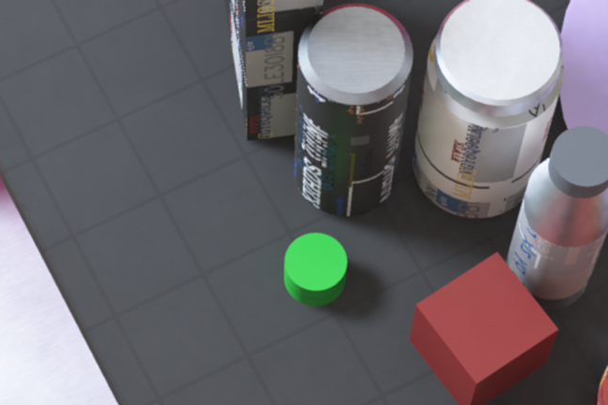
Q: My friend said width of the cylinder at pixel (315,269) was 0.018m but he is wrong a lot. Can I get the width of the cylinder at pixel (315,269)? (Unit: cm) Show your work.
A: Distance from the camera ≈ 104.1 cm
Edge pixels: (284, 269), (345, 269)
Apparent size = 345 − 284 = 61 px
Focal length ≈ 2090 px
Physical size = distance from the camera × apparent size ÷ focal length = 104.1 × 61 ÷ 2090 = 3.0 cm
